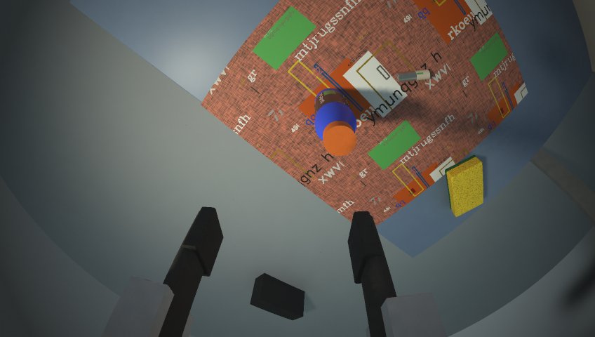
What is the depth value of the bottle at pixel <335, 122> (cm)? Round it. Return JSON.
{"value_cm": 20}
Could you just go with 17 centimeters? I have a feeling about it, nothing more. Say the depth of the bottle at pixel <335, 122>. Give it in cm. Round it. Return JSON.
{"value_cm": 20}
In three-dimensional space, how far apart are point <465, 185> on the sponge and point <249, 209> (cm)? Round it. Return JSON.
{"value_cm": 110}
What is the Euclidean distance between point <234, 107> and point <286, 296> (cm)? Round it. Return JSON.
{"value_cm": 161}
